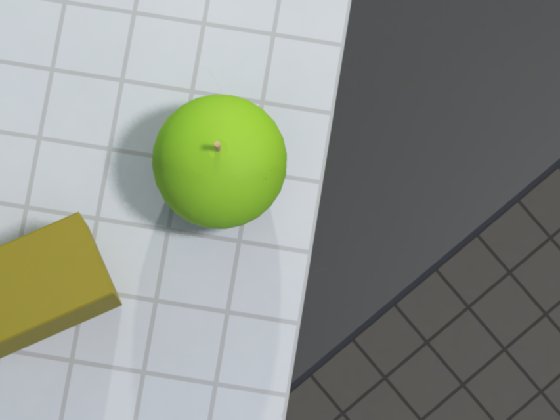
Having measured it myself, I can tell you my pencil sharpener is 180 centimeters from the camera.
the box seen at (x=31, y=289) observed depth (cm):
73.1
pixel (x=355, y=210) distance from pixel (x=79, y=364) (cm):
14.5
